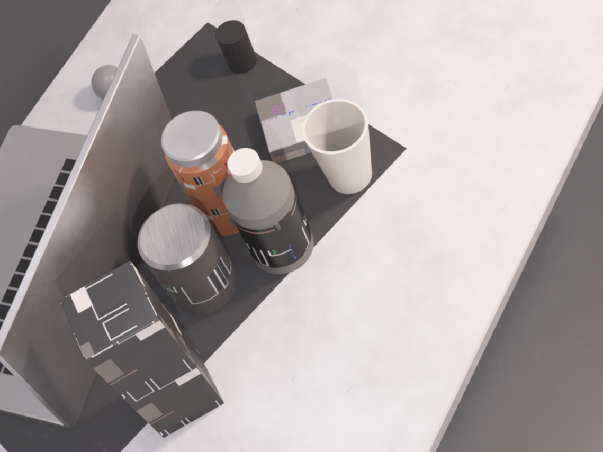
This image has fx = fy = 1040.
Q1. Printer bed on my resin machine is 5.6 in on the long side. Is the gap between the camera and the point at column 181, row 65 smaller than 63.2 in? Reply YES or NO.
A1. YES.

